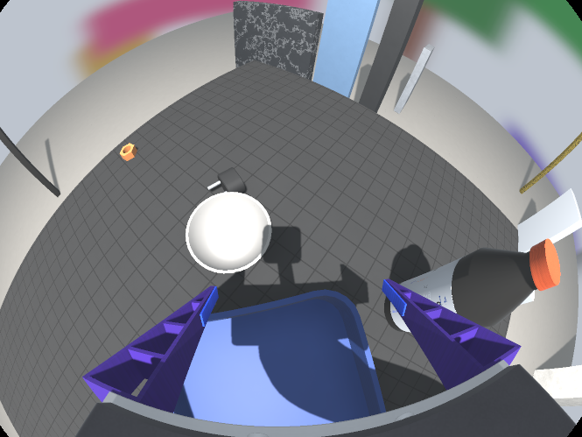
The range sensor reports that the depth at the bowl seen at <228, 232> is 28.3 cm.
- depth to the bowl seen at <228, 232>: 28.3 cm
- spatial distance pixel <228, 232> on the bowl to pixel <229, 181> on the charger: 6.9 cm
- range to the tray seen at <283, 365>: 21.8 cm
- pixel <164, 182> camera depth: 31.2 cm
